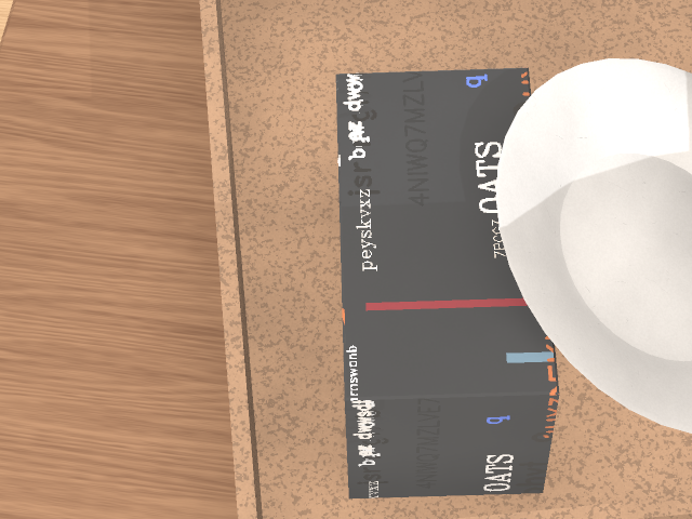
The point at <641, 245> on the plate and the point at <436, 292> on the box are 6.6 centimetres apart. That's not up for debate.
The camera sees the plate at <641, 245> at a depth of 52.7 centimetres.
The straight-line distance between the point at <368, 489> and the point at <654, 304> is 9.5 centimetres.
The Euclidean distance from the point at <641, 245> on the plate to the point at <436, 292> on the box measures 6.6 centimetres.
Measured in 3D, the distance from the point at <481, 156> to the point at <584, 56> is 11 centimetres.
